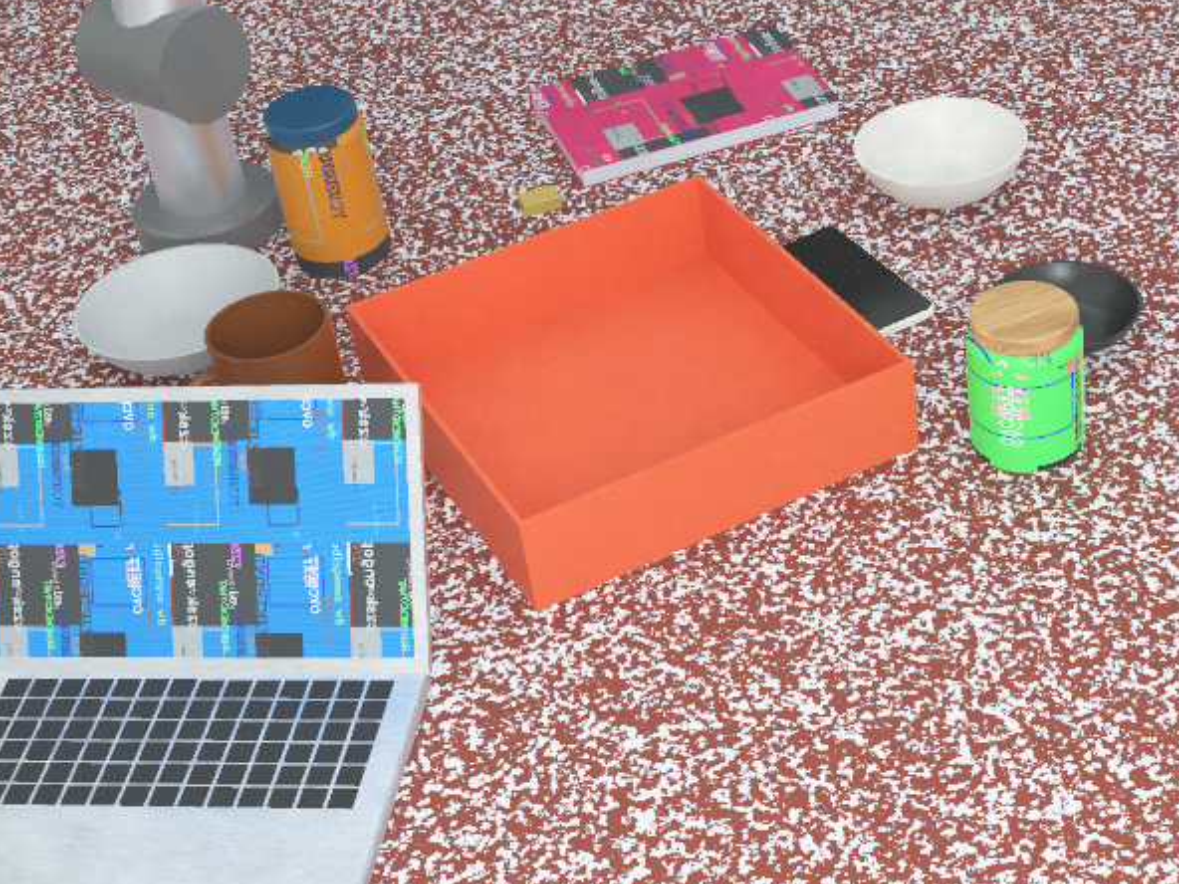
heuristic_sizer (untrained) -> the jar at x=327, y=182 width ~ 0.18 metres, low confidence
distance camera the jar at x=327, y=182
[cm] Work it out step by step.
Actual size ~ 7.9 cm
Edge pixels: (279, 193), (376, 171)
Size in the image = sqrt((376 - 279)**2 + (193 - 171)**2) = 99 px
Focal length ~ 2310 px
Distance from the camera = focal length * actual size / size in the image = 2310 * 7.9 / 99 = 184.3 cm
